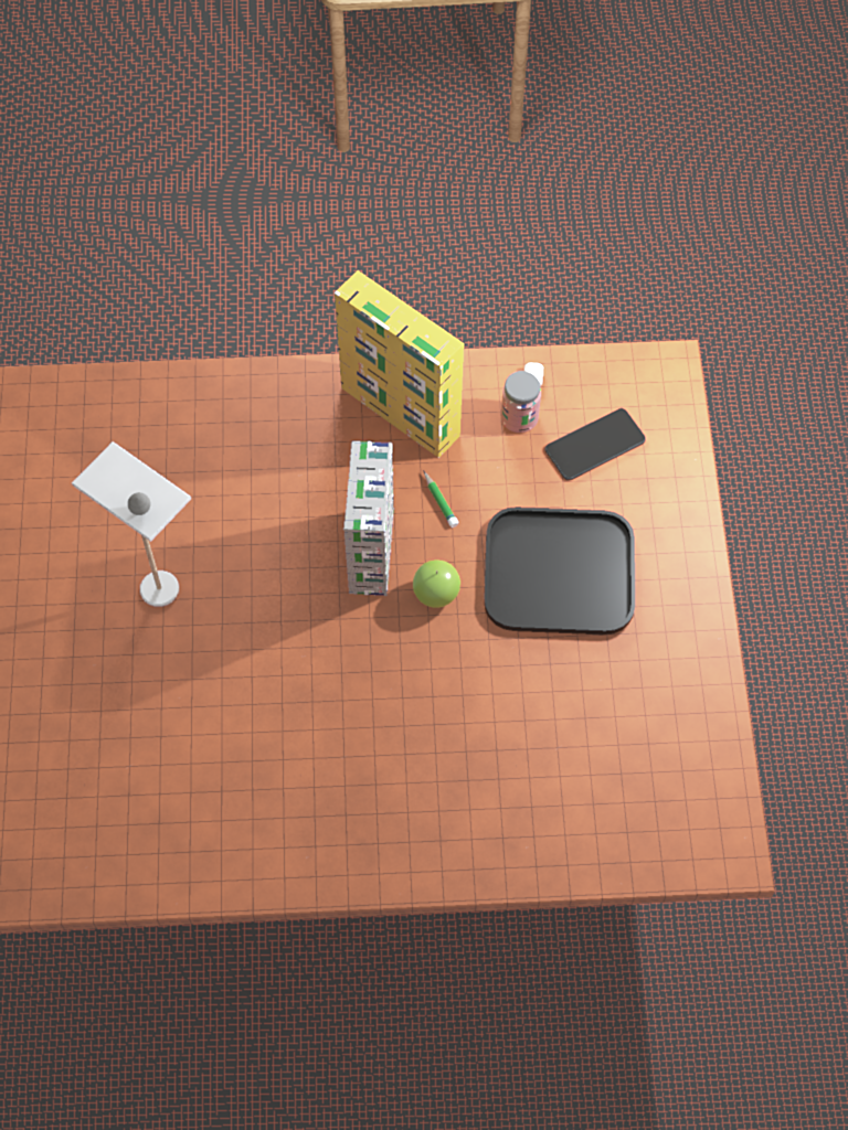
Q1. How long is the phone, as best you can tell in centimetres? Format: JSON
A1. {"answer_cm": 15}

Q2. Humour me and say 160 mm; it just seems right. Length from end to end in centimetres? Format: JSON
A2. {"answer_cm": 15}

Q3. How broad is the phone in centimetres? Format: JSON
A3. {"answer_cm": 7}

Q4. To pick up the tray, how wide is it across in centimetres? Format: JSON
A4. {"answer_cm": 23}

